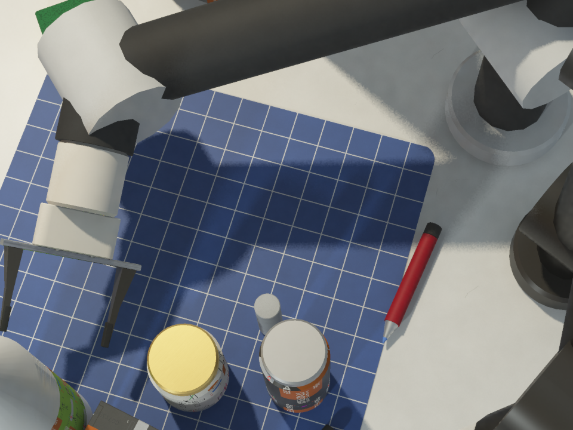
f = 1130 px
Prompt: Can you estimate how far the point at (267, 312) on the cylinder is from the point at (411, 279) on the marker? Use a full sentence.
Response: Taking depth into account, the point at (411, 279) on the marker and the point at (267, 312) on the cylinder are 16.4 centimetres apart.

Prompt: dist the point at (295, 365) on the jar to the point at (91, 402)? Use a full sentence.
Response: From the point at (295, 365) on the jar to the point at (91, 402) it is 25.8 centimetres.

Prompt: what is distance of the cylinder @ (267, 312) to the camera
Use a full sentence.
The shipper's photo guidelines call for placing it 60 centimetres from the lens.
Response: Relative to the camera, the cylinder @ (267, 312) sits at a depth of 108.6 centimetres.

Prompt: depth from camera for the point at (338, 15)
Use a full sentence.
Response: The point at (338, 15) is at a depth of 98.8 centimetres.

